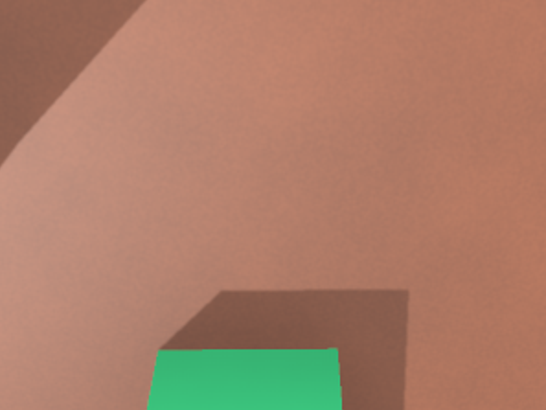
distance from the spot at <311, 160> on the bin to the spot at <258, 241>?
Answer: approx. 1.6 cm
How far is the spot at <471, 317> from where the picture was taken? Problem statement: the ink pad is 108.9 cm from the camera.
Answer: approx. 19.5 cm
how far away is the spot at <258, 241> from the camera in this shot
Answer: approx. 19.1 cm
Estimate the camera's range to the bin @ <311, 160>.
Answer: approx. 18.5 cm
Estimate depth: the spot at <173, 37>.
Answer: approx. 17.8 cm
